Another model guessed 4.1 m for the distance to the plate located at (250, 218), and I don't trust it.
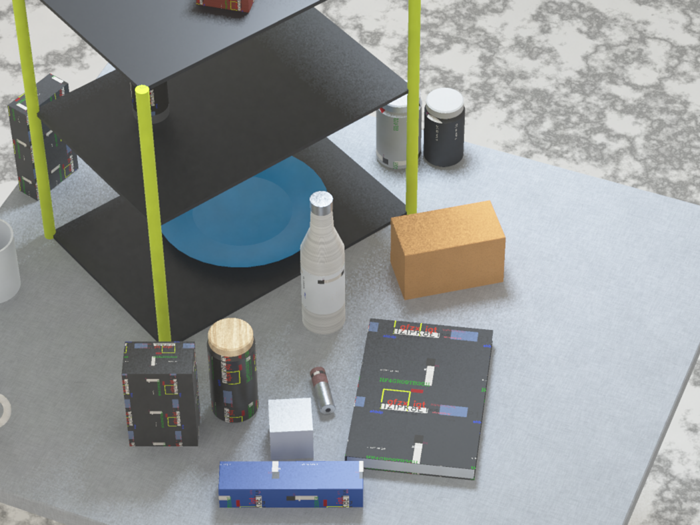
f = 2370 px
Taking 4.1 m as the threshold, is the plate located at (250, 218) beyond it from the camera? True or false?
false
